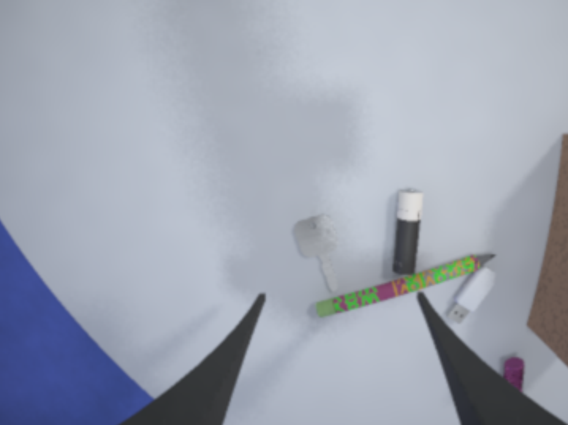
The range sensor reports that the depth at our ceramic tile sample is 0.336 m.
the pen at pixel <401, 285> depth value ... 0.223 m
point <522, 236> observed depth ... 0.217 m
